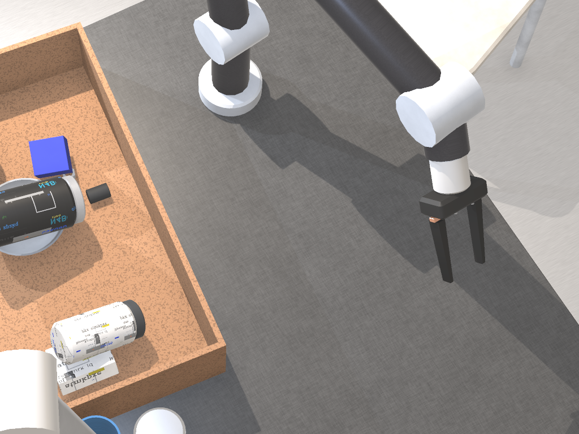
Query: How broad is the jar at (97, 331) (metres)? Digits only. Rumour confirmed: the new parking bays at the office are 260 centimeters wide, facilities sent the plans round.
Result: 0.06
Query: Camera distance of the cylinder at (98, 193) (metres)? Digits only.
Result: 2.15
